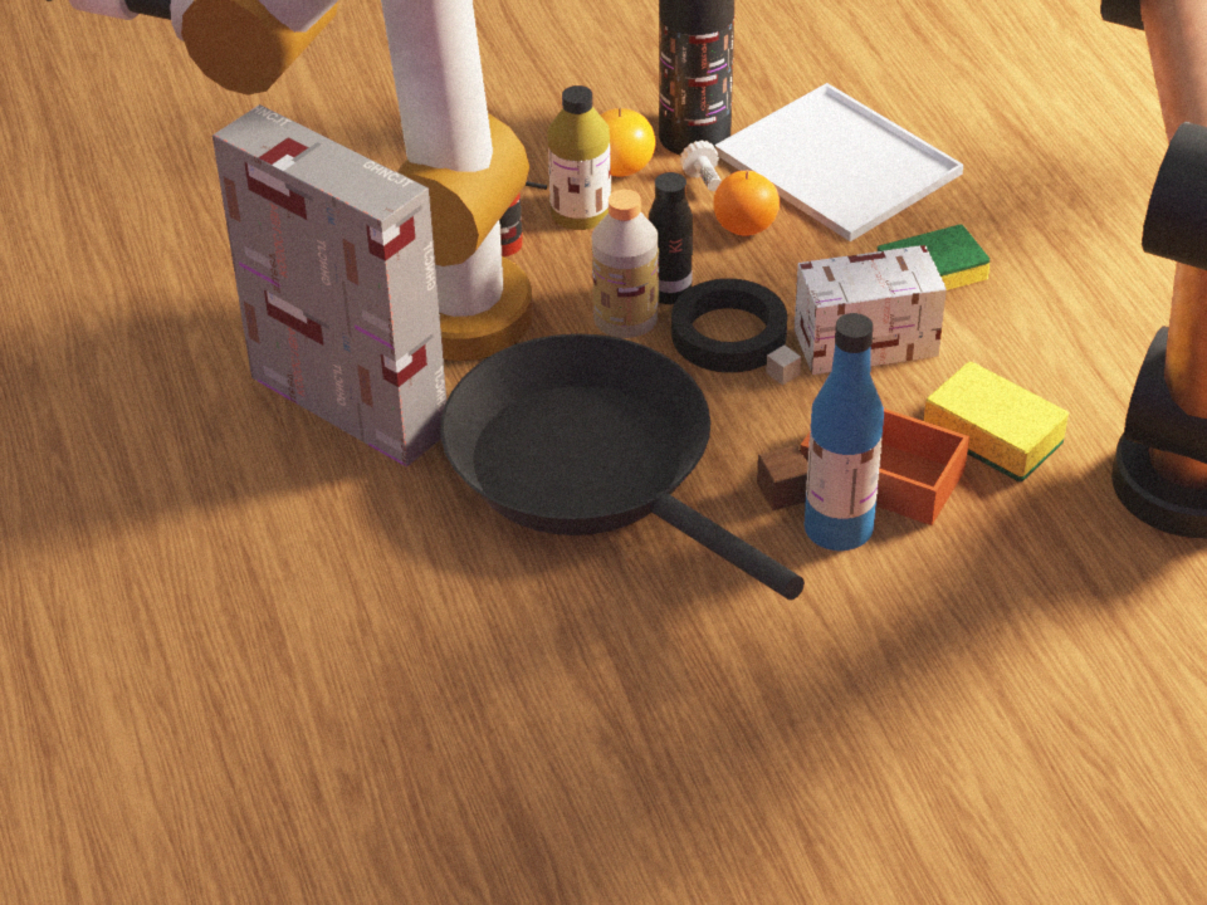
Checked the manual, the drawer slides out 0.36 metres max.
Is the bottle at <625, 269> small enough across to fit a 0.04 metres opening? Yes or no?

No.

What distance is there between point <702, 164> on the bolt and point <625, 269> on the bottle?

~0.26 metres

